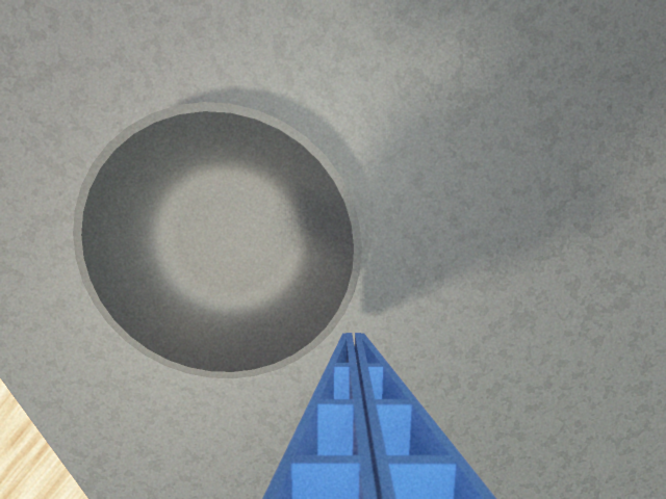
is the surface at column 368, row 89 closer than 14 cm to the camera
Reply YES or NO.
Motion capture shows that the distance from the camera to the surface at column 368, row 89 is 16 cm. NO
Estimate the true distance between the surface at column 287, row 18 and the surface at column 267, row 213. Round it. 8 cm
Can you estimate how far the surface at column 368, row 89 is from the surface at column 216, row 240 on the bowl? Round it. 9 cm
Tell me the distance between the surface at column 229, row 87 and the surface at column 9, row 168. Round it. 10 cm
